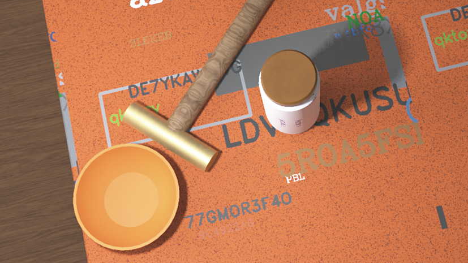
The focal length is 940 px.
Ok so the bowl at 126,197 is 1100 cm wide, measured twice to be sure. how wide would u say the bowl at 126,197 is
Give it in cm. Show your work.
1100 cm can't be right, so I'll go by the picture.
Distance from the camera ≈ 101.4 cm
Edge pixels: (73, 196), (178, 196)
Size in pixels = 178 − 73 = 105 px
Real size = distance from the camera × size in pixels ÷ focal length = 101.4 × 105 ÷ 940 = 11.3 cm
